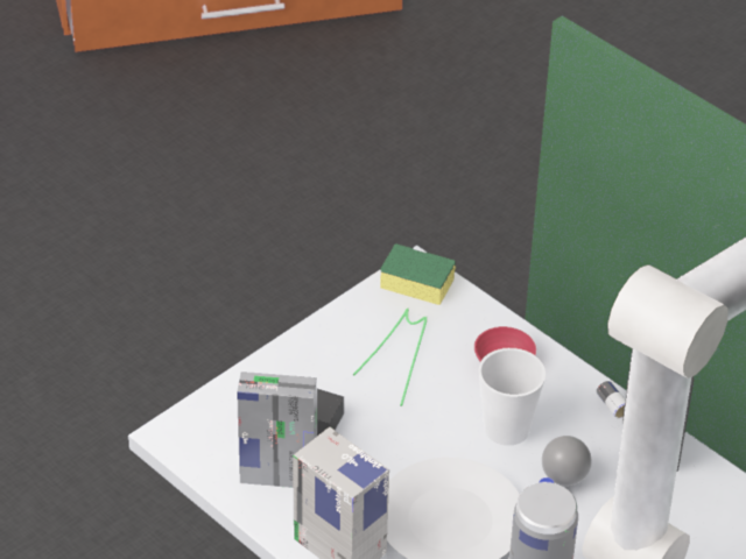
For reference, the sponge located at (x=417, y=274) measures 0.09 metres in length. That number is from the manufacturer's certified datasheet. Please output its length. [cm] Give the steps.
Physical size ≈ 9.0 cm, as given
Answer: 9.0 cm
